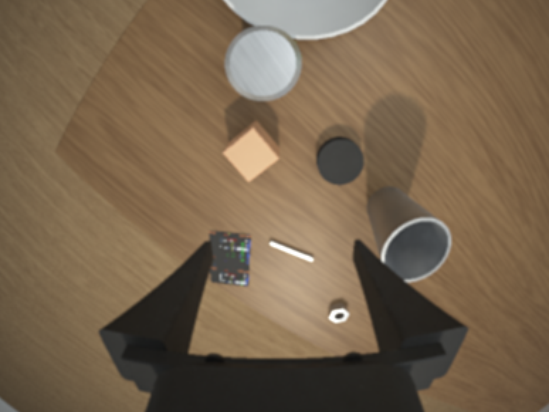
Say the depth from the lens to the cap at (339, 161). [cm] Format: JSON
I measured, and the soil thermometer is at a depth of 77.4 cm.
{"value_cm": 34.7}

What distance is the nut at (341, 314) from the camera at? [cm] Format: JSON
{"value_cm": 46.1}

